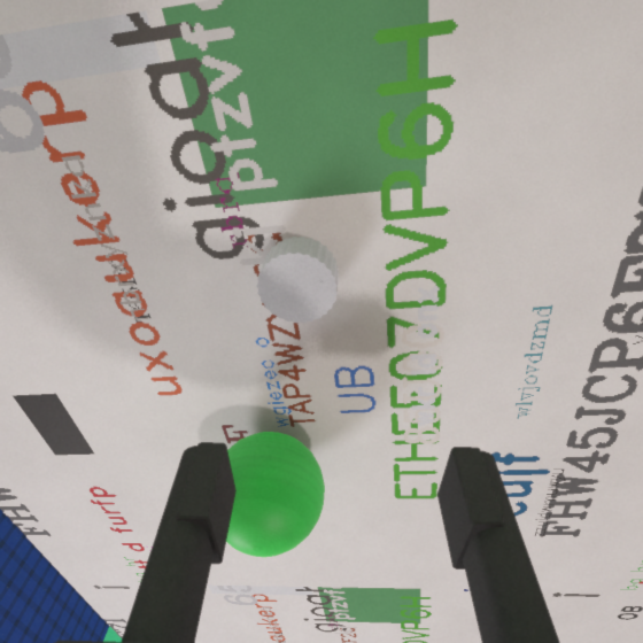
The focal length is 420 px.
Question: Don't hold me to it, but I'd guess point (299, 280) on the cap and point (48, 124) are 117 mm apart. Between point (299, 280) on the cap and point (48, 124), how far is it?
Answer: 103 mm

